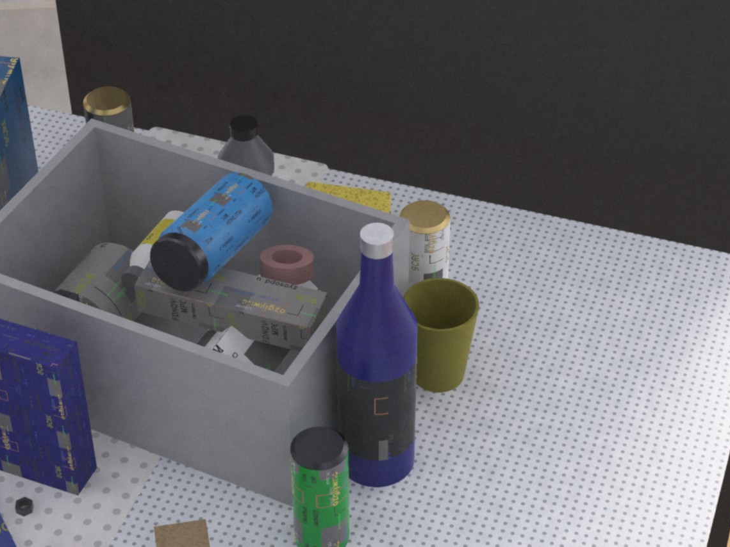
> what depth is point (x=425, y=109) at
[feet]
7.2 feet
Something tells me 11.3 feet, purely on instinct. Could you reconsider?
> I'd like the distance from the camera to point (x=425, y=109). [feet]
7.2 feet
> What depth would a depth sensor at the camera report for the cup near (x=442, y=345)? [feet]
5.9 feet
